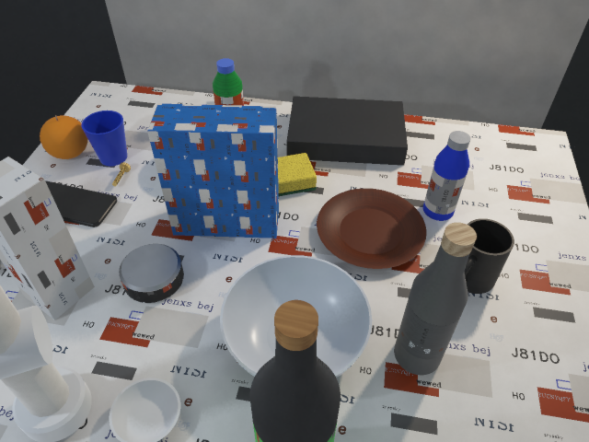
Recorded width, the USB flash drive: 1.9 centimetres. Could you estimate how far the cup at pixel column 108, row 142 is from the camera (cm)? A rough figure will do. 87 centimetres
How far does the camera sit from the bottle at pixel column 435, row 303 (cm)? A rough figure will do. 54 centimetres
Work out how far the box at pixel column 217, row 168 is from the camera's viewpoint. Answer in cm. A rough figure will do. 70 centimetres
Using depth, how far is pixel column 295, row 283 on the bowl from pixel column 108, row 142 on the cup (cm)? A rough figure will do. 41 centimetres
